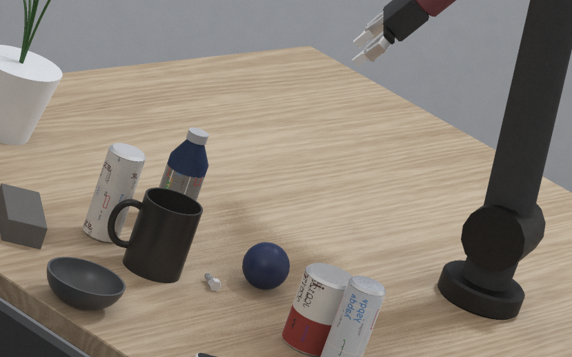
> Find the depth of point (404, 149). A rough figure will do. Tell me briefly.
About 5 m from the camera.
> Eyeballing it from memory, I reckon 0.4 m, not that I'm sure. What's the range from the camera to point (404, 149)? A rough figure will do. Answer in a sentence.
Point (404, 149) sits about 5 m away.
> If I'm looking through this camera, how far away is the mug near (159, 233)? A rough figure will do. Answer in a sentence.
I'd say 4.1 m.
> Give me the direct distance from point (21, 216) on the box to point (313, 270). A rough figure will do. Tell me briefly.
0.4 m
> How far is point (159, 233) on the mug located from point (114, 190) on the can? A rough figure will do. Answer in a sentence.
They're about 0.1 m apart.
